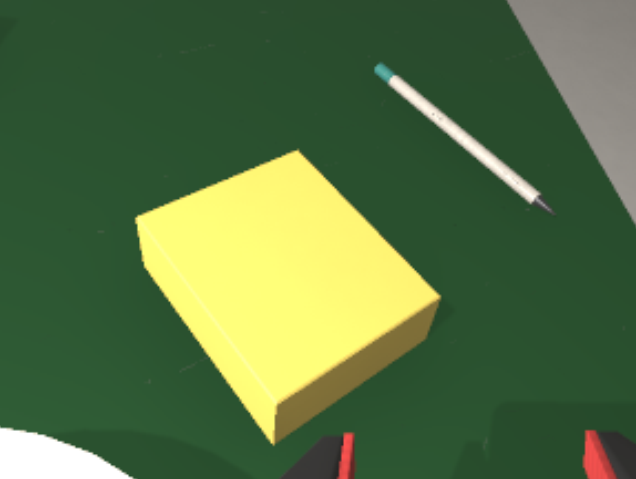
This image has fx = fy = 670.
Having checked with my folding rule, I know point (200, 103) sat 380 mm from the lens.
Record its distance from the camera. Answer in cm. 38 centimetres
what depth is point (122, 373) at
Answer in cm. ~27.5 centimetres
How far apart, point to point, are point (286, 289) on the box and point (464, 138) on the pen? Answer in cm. ~16.1 centimetres
